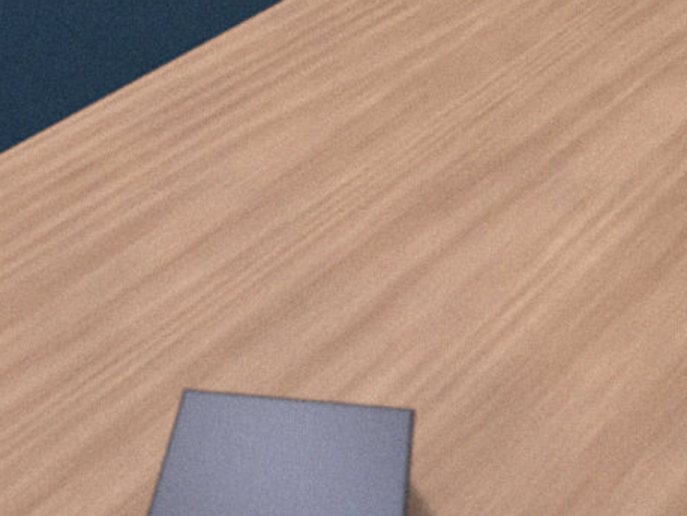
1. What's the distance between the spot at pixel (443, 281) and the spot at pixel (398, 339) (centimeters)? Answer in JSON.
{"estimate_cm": 2.4}
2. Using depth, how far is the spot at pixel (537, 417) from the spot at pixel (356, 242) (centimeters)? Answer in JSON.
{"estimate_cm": 7.4}
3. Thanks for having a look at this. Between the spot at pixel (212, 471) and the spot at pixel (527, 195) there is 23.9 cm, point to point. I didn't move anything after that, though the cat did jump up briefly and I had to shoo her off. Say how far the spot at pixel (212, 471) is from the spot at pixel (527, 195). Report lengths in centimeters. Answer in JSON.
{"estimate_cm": 23.9}
